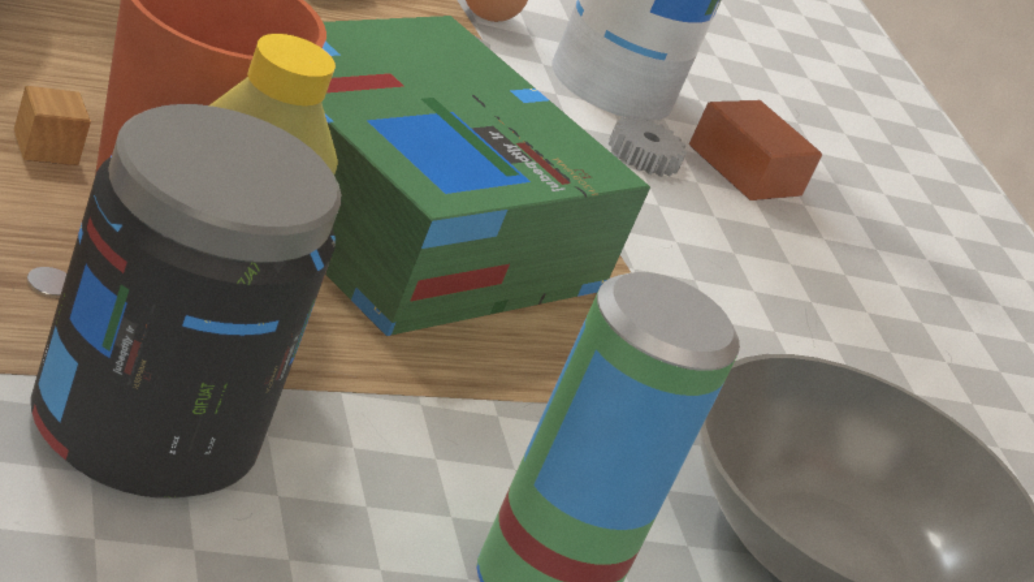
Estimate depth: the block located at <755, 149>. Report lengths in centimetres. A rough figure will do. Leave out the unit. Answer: 108
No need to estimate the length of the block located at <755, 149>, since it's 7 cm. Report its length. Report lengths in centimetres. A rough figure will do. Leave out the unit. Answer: 7
